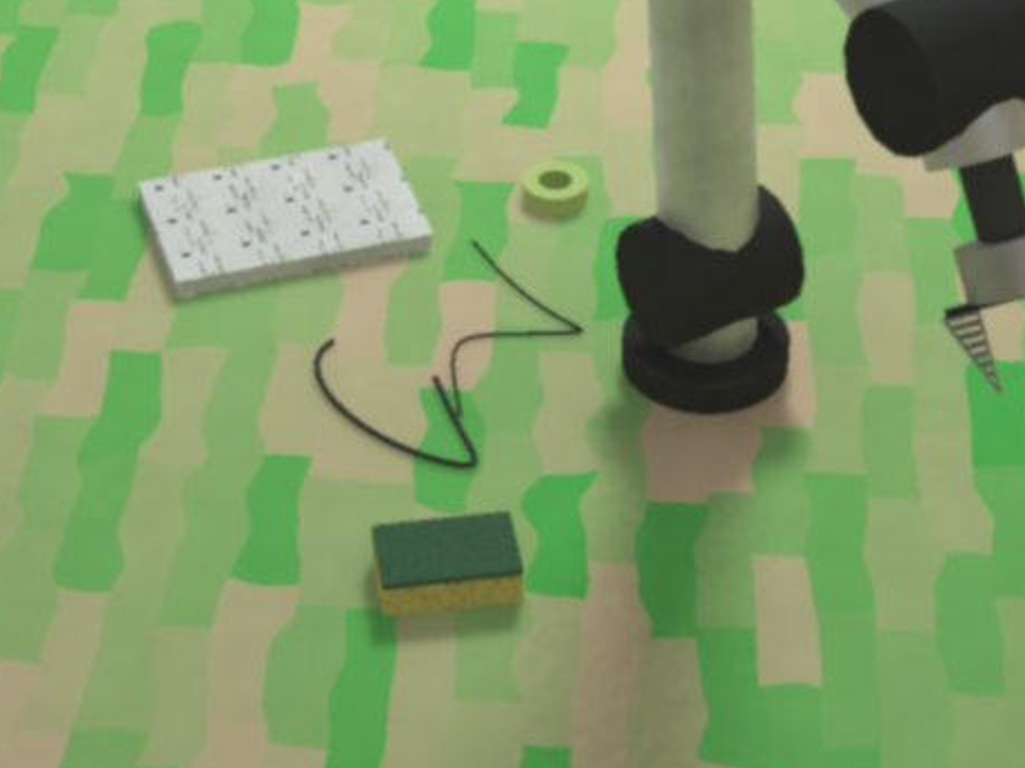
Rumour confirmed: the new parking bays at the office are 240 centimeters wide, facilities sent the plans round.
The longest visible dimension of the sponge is 11 centimeters.
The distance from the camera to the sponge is 233 centimeters.
